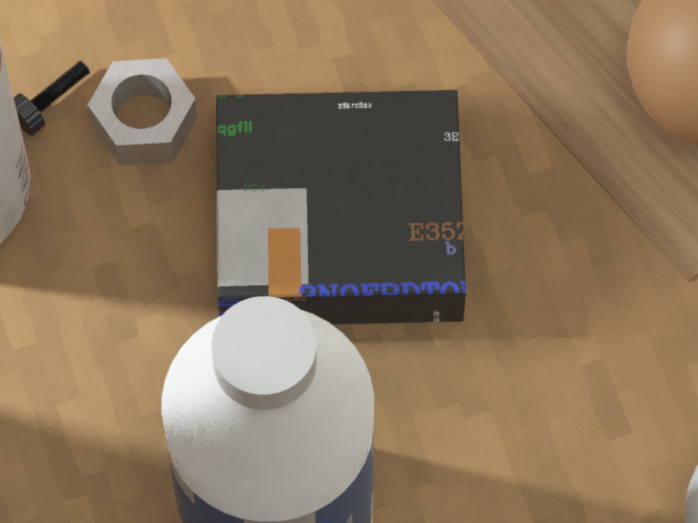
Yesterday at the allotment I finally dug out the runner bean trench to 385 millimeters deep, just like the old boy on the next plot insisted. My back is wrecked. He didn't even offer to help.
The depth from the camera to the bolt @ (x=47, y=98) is 1104 millimeters.
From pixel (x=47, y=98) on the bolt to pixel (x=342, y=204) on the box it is 115 millimeters.
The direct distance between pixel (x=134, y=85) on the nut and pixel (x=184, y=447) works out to 204 millimeters.
